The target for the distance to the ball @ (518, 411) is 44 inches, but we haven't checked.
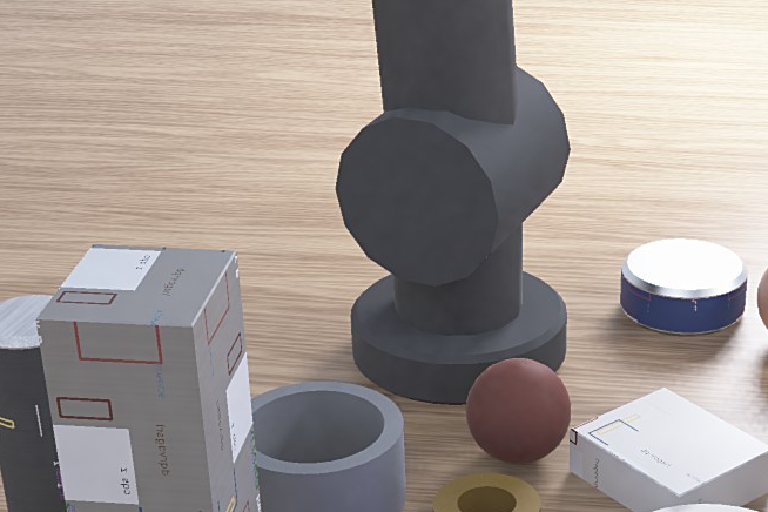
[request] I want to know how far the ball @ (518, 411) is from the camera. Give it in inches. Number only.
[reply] 36
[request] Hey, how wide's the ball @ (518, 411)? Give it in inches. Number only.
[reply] 2.3
